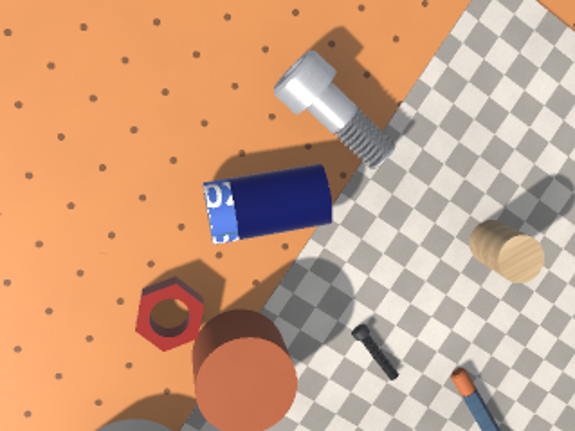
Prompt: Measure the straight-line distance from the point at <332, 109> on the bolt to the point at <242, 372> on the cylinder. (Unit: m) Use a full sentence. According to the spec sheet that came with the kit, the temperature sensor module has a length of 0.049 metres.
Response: Going straight from the point at <332, 109> on the bolt to the point at <242, 372> on the cylinder covers 0.112 metres.

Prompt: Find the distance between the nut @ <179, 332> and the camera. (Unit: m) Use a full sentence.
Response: Measured from the camera, the nut @ <179, 332> is 0.387 metres away.

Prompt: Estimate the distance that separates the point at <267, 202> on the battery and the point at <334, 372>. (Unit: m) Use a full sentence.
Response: Taking depth into account, the point at <267, 202> on the battery and the point at <334, 372> are 0.093 metres apart.

